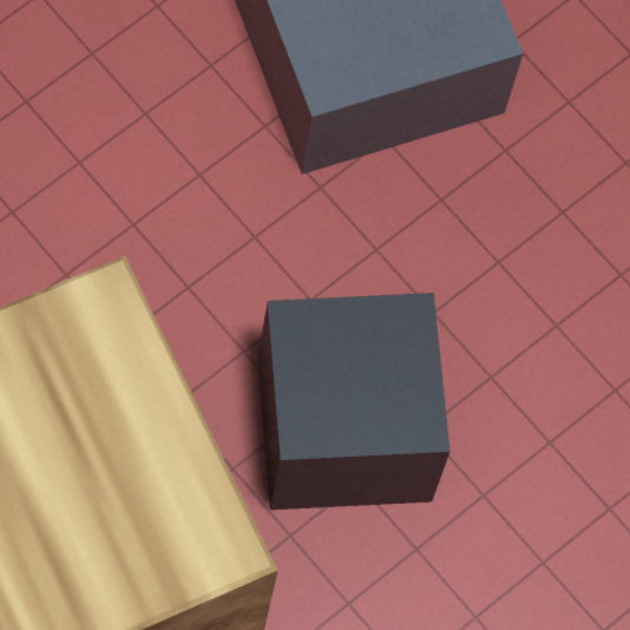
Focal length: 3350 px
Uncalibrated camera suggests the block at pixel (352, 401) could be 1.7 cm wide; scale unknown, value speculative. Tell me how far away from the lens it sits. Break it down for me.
Physical span ≈ 3.0 cm
Edges: (262, 405), (444, 396)
Span in the image = sqrt((444 - 262)^2 + (405 - 396)^2) = 182 px
Depth = focal length * physical span / span in the image = 3350 * 3.0 / 182 = 55.2 cm
